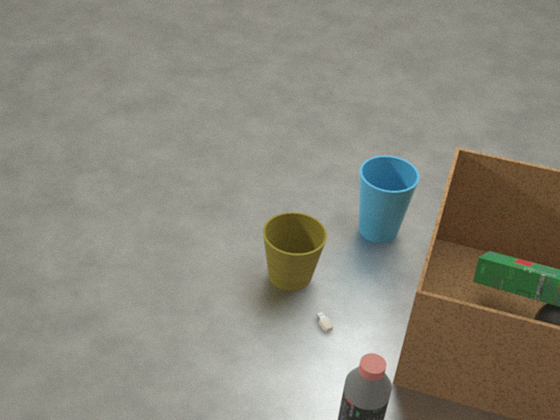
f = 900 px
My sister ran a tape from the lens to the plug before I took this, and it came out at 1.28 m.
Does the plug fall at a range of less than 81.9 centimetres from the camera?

nope

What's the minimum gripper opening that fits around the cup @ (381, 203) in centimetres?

about 7.7 centimetres

